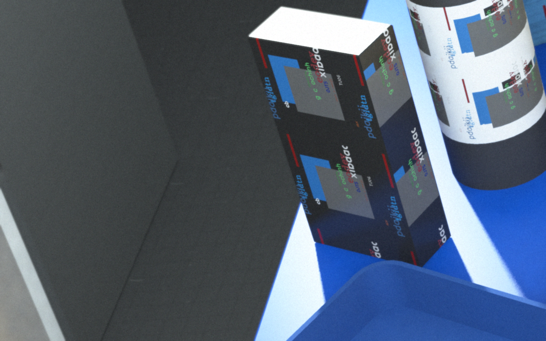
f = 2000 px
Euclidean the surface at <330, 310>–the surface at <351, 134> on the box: 0.1 metres
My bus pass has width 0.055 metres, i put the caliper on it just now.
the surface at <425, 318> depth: 1.3 metres
